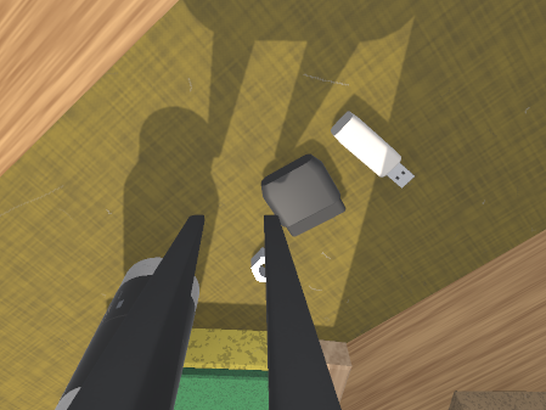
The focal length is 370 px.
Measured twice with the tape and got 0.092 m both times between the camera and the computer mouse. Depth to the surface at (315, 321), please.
0.227 m.
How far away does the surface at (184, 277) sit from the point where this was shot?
0.116 m.
